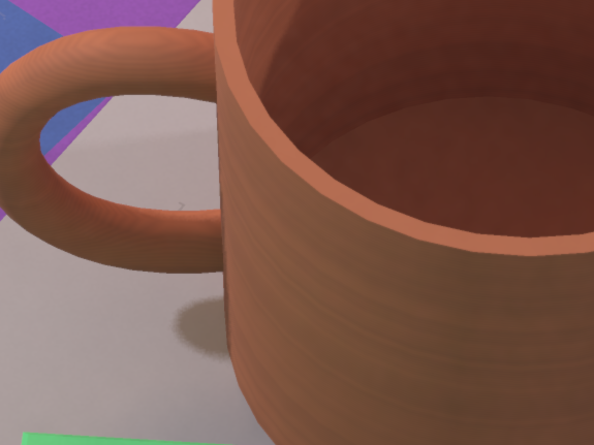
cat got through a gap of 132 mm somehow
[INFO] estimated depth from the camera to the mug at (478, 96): 528 mm
